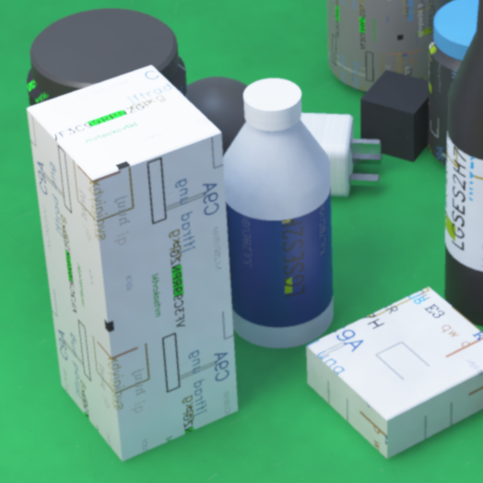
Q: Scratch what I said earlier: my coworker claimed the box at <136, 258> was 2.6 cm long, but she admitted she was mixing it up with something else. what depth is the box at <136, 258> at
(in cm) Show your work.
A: Real size ≈ 19.7 cm
Opposite edges: (118, 77), (164, 443)
Size in pixels = √((164 − 118)² + (443 − 77)²) = 369 px
Focal length ≈ 2070 px
Distance from the camera = focal length × real size ÷ size in pixels = 2070 × 19.7 ÷ 369 = 110.5 cm
